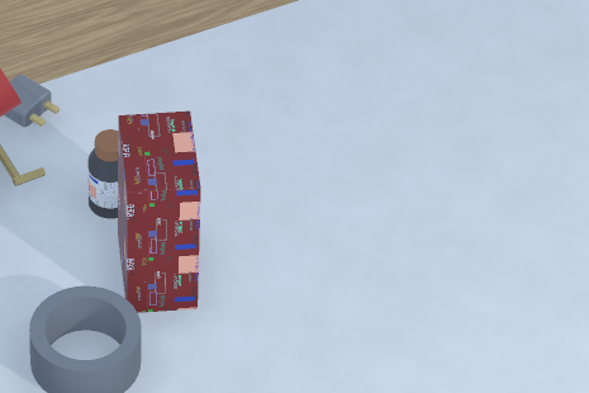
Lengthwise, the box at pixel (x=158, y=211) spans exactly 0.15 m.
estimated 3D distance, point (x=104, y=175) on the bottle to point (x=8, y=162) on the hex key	0.1 m
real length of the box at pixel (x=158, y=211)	0.15 m
